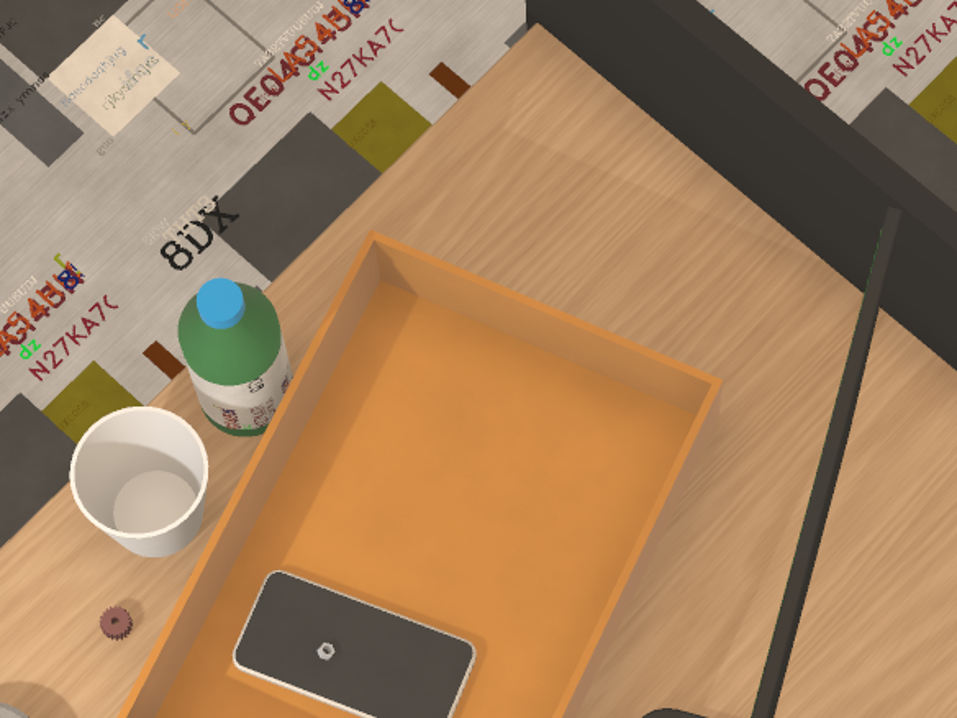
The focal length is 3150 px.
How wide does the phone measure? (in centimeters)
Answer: 7 cm
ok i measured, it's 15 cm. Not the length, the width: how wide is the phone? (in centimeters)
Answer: 15 cm
